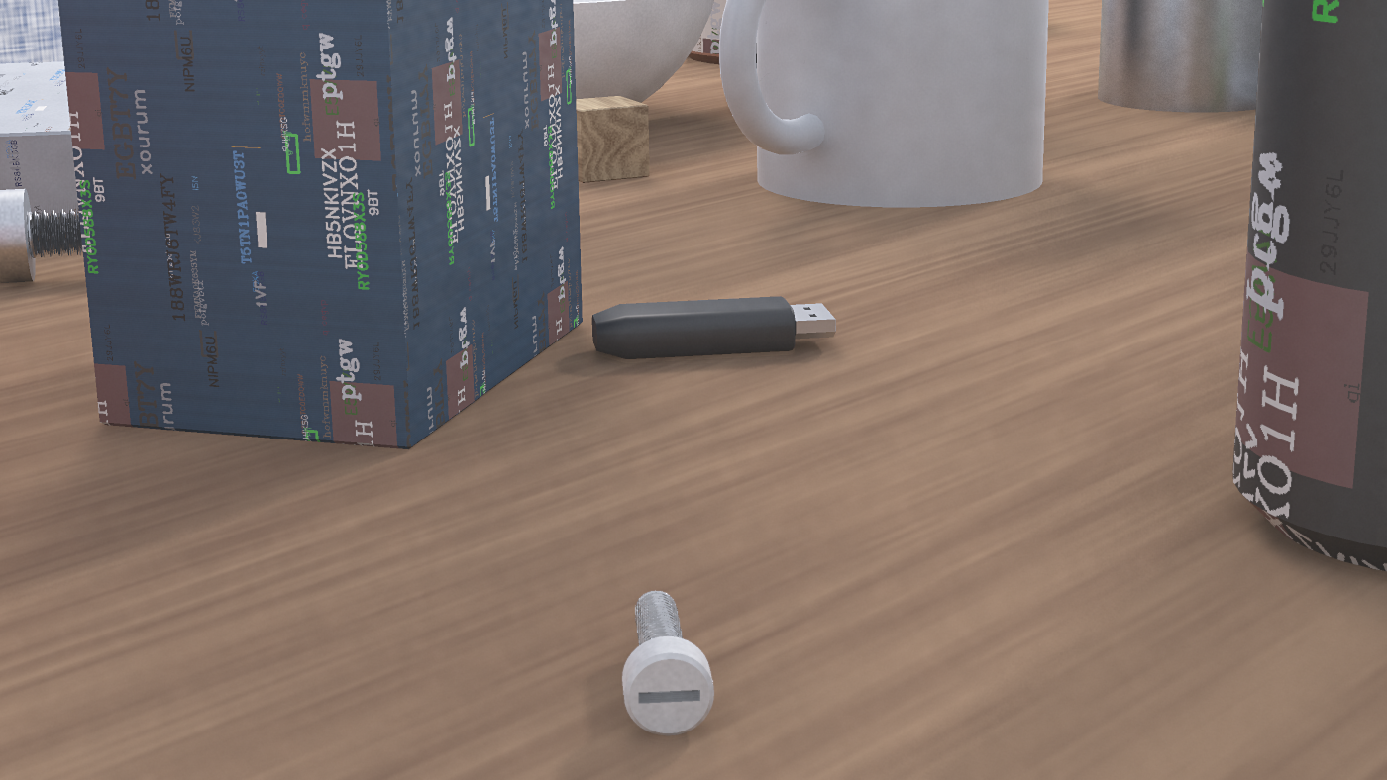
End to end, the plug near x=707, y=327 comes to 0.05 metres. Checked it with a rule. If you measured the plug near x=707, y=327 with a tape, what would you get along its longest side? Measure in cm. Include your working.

True span ≈ 5.0 cm (from the question)
So the length is 5.0 cm.
